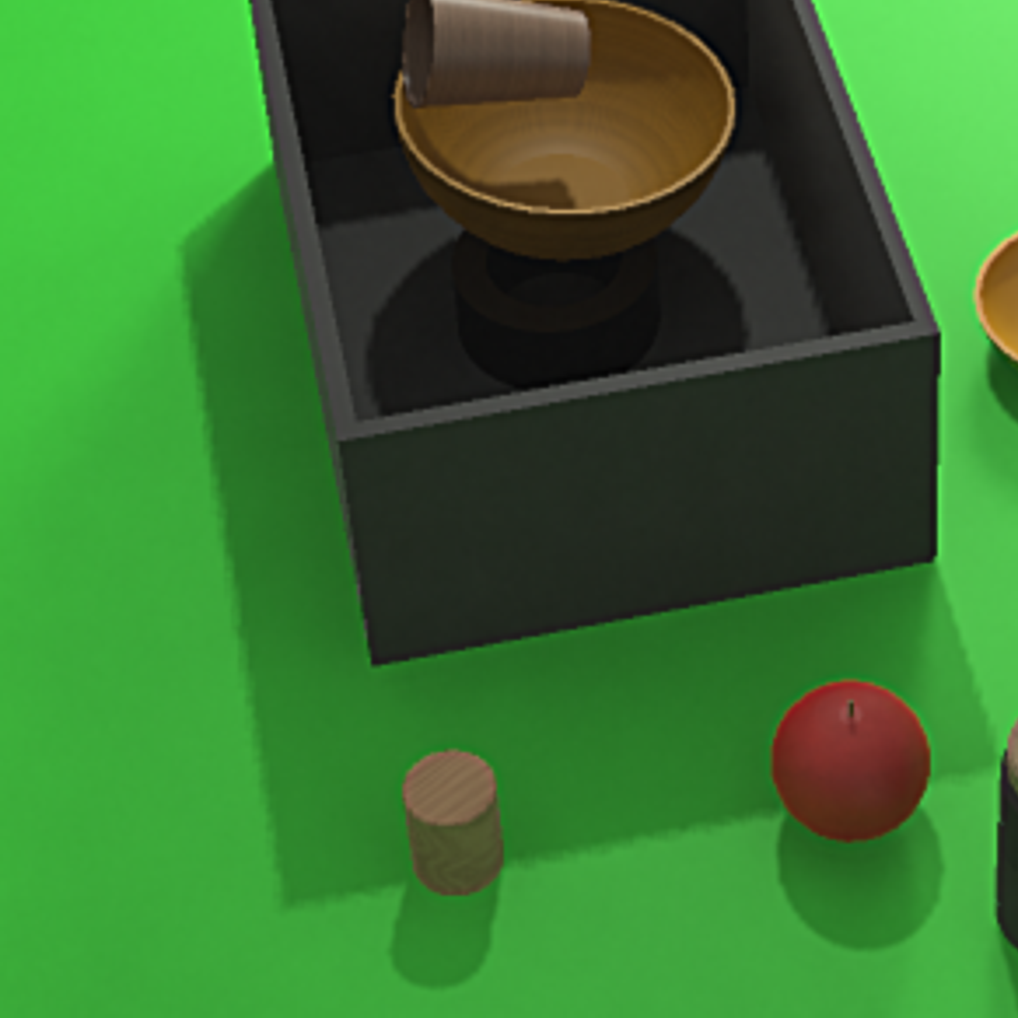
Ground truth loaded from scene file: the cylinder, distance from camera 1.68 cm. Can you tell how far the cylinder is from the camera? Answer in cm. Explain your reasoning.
1.68 cm can't be right, so I'll go by the picture.
Physical span ≈ 7.0 cm
Endpoints: (444, 752), (462, 895)
Span in pixels = √((462 − 444)² + (895 − 752)²) = 144 px
Focal length ≈ 3500 px
Distance = focal length × physical span / span in pixels = 3500 × 7.0 / 144 = 170.1 cm
